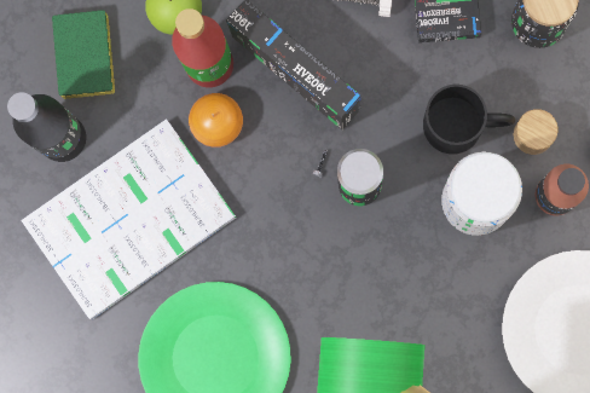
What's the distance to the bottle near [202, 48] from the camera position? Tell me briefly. 174 cm from the camera.
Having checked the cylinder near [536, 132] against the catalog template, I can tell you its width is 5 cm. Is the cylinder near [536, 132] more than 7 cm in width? no
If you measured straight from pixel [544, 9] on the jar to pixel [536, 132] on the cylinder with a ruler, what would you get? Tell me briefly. It comes to 16 cm.
